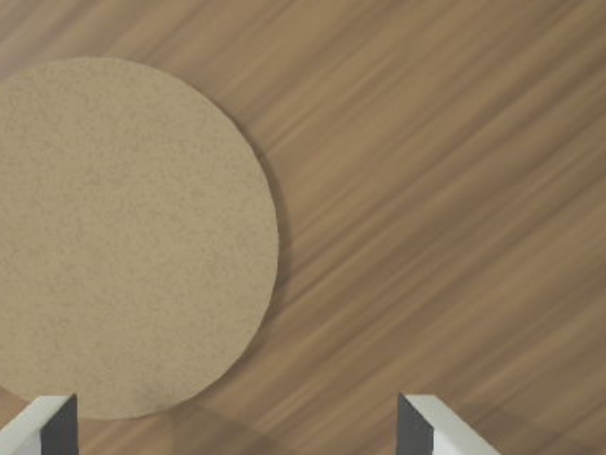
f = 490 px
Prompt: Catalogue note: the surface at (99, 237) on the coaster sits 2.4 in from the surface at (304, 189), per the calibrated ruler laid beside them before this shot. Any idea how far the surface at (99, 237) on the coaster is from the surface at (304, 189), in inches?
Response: 2.4 in

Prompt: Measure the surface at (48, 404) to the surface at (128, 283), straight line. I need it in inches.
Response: 1.6 in

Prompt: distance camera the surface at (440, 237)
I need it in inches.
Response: 5.8 in

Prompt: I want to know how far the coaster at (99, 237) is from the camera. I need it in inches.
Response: 5.3 in

